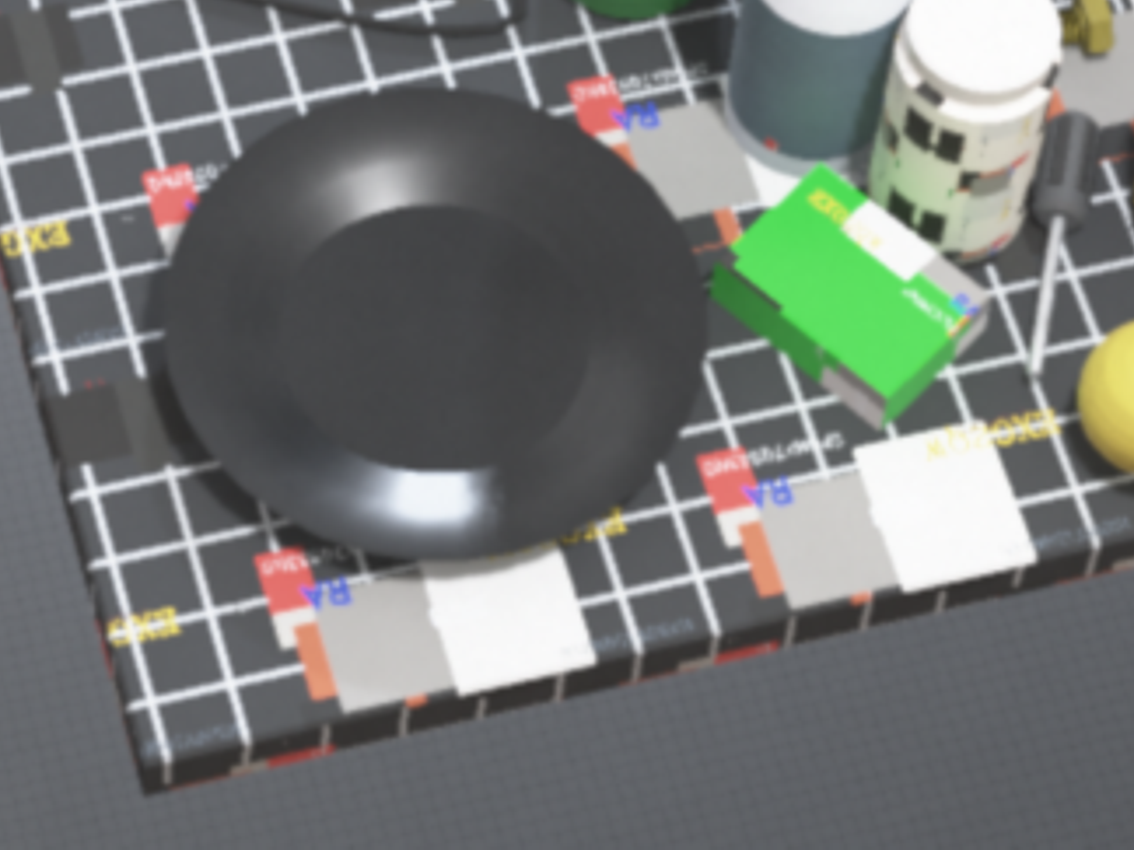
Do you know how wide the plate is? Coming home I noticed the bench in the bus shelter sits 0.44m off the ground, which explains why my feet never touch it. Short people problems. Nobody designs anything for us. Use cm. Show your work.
Depth ~ 234.5 cm
Opposite edges: (162, 323), (705, 323)
Size in the image = 705 - 162 = 543 px
Focal length ~ 5820 px
Real size = depth * size in the image / focal length = 234.5 * 543 / 5820 = 21.9 cm
